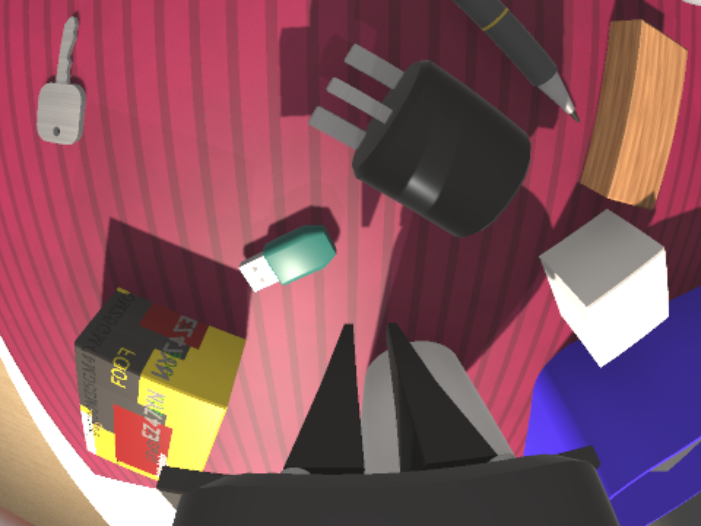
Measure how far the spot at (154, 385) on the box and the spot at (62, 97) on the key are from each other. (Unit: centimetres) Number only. 11.5
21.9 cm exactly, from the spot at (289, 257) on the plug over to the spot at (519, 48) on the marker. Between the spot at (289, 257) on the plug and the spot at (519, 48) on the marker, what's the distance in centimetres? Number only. 21.9
